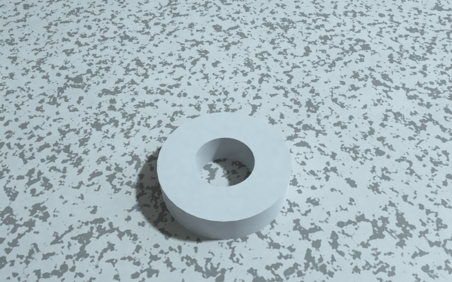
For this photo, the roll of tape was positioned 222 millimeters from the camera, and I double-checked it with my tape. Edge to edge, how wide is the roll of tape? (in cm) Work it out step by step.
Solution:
Depth = 22.2 cm (your figure)
Edges: (158, 175), (290, 175)
Size in the image = 290 - 158 = 132 px
Focal length ≈ 400 px
Actual size = depth × size in the image / focal length = 22.2 × 132 / 400 = 7.3 cm
